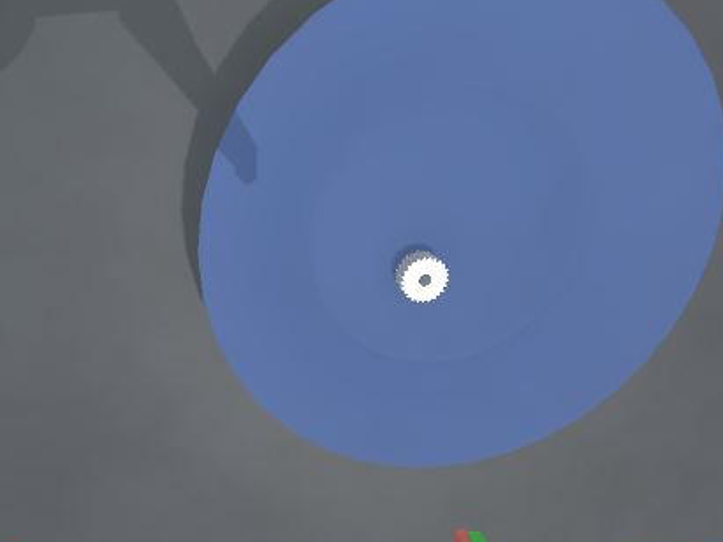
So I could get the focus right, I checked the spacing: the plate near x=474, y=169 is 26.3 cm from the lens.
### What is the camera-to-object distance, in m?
0.263 metres from the camera.

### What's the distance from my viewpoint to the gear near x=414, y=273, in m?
It's 0.264 metres away.

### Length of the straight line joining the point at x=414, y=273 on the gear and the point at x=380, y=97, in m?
I get 0.078 metres.

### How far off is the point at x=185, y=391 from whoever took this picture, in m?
That's 0.272 metres.

